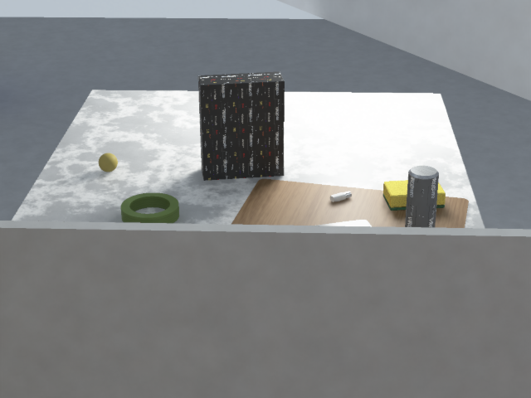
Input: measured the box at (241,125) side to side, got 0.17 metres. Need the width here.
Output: 0.17 metres
